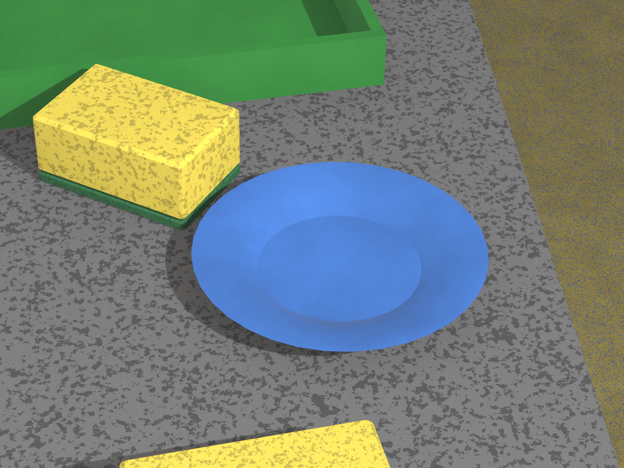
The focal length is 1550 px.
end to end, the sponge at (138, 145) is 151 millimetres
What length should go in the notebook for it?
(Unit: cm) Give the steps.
True size ≈ 15.1 cm (from the question)
No estimate is needed, so the answer is 15.1 cm.
